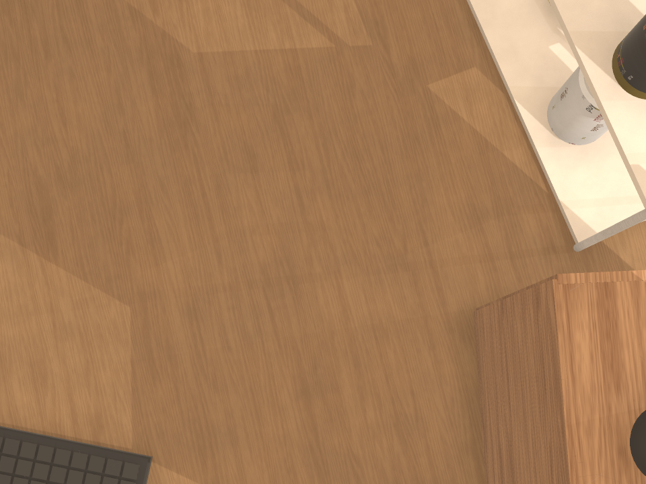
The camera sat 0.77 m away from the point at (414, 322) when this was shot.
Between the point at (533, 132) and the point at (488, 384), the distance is 0.235 m.
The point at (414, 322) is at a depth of 0.77 m.
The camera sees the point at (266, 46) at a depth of 0.808 m.
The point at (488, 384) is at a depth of 0.715 m.
